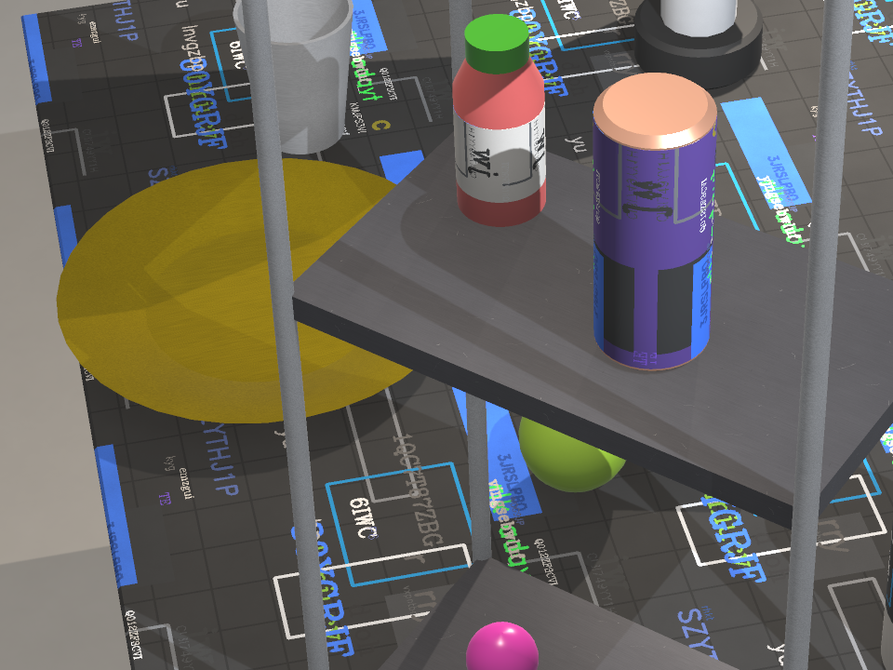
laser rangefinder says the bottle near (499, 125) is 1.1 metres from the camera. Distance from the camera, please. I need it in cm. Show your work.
Depth = 110.0 cm (your figure)
There's nothing to calculate: the depth is 110.0 cm.
